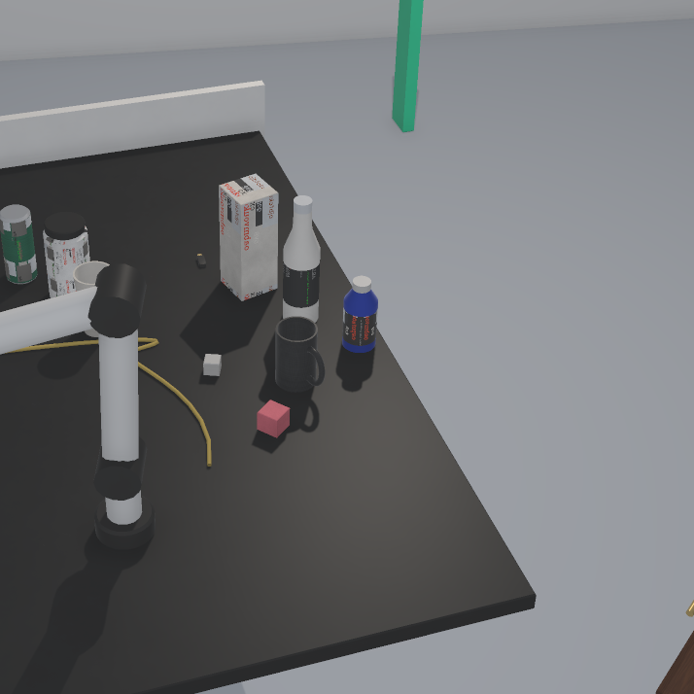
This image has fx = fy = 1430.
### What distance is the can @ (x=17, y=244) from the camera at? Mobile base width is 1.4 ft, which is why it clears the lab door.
about 7.8 ft

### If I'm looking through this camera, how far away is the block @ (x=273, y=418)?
about 7 ft

